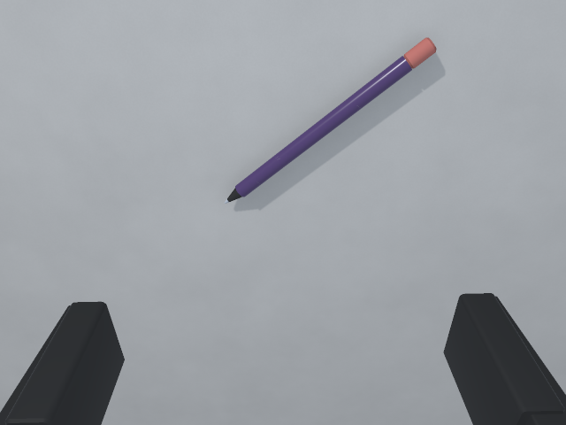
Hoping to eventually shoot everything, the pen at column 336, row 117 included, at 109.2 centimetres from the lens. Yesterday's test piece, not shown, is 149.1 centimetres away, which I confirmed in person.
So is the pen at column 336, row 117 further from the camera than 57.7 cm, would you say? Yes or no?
No.
